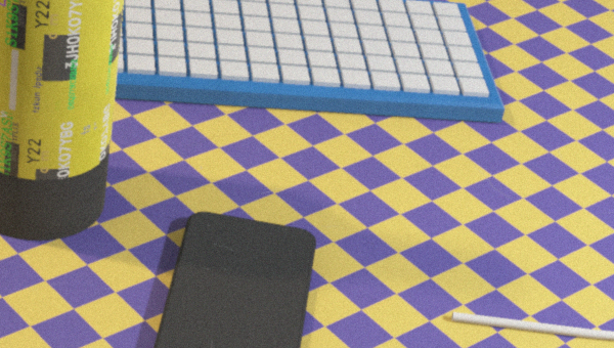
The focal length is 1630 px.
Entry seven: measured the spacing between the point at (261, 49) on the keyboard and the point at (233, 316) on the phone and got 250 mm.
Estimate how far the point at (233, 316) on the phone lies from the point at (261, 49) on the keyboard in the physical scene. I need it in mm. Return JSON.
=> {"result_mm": 250}
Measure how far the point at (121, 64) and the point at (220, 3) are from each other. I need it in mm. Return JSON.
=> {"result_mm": 106}
